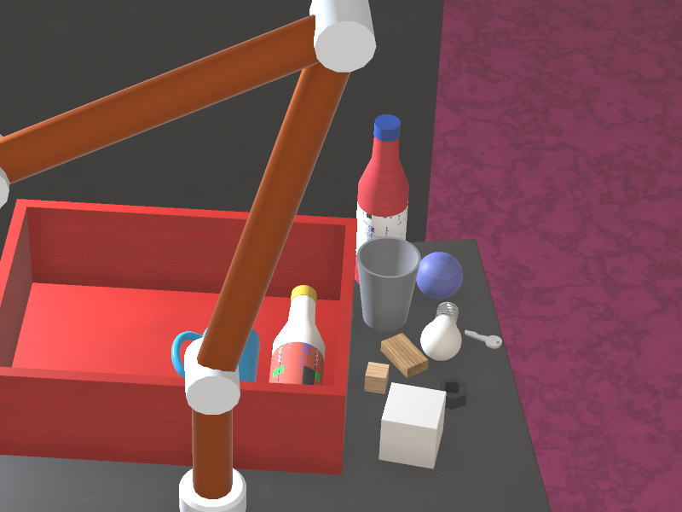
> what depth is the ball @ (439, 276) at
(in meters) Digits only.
2.5
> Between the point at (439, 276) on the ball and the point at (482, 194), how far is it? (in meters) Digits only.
1.44
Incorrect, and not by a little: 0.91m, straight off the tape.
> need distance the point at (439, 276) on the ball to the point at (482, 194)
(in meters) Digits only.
0.91
